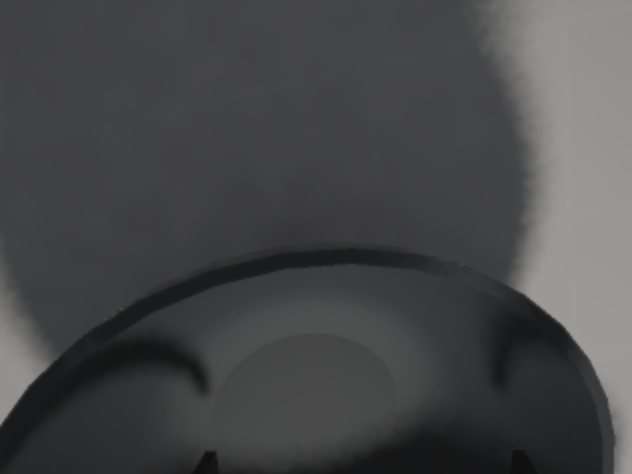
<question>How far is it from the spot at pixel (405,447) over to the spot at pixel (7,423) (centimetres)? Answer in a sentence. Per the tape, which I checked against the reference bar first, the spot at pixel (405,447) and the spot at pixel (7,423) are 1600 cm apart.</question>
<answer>About 11.2 cm, going by the photo. Is 1600 cm a typo?</answer>
